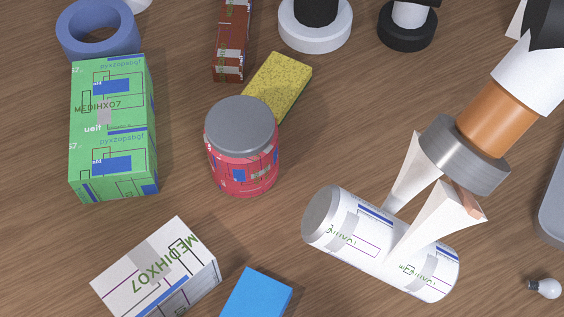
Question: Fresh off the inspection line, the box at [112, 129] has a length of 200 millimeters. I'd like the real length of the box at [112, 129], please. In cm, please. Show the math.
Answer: Real span ≈ 20.0 cm (given)
There's nothing to calculate: the length is 20.0 cm.
